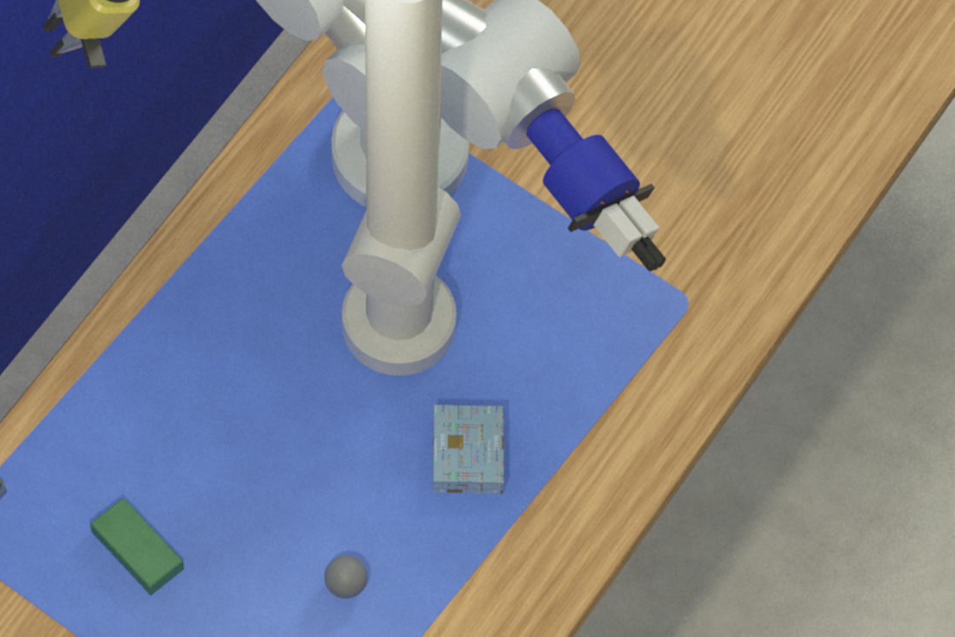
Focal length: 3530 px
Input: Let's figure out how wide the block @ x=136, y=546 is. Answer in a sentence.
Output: For the block @ x=136, y=546, the width is 0.05 m.
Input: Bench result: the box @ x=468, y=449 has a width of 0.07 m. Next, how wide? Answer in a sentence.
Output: Width-wise, the box @ x=468, y=449 comes in at 0.07 m.
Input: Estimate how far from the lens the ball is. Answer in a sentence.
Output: Along the camera's viewing axis, the ball is 3.45 m out.
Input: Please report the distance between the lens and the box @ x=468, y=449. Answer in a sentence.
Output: In camera coordinates, the box @ x=468, y=449 has a depth of 3.53 m.
